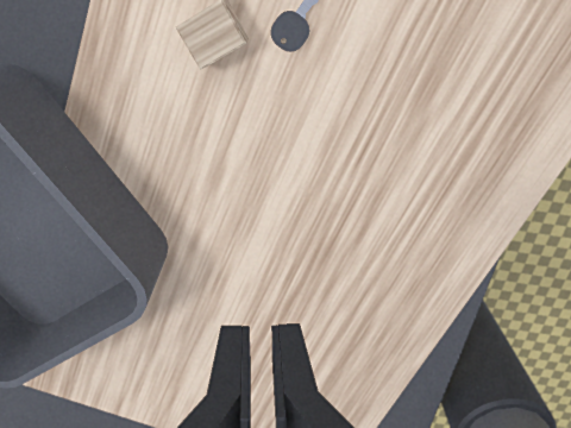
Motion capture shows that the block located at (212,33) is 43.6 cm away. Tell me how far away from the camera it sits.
43.6 cm.

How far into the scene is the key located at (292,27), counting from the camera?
46.4 cm.

